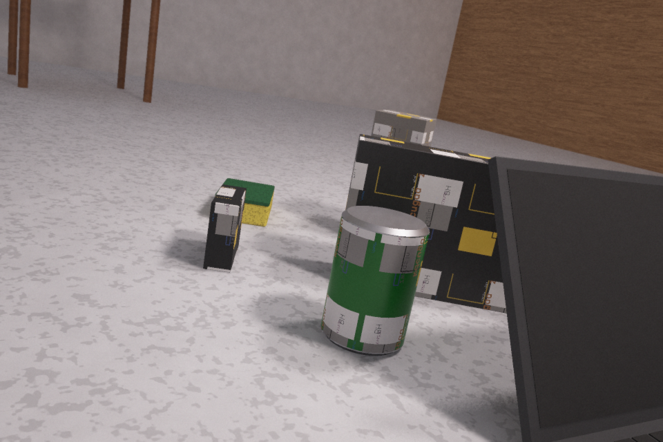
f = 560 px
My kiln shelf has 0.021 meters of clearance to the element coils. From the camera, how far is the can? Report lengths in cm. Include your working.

True span ≈ 12.3 cm
Edges: (359, 354), (388, 209)
Apparent span = √((388 - 359)² + (354 - 209)²) = 148 px
Depth = focal length × true span / apparent span = 560 × 12.3 / 148 = 46.5 cm
